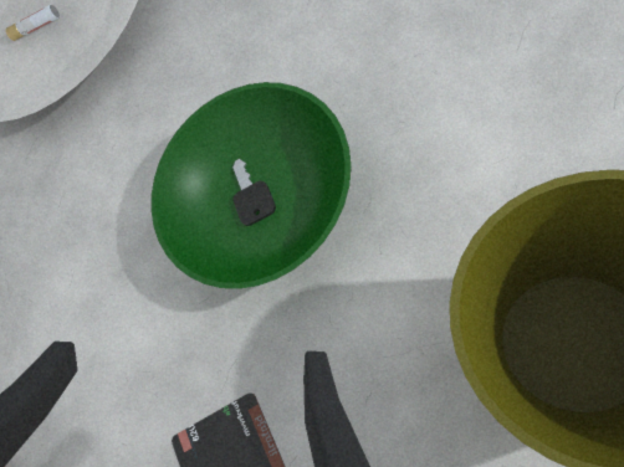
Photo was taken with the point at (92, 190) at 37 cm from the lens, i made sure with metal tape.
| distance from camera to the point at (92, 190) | 37 cm |
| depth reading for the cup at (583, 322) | 24.3 cm |
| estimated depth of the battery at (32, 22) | 42.6 cm |
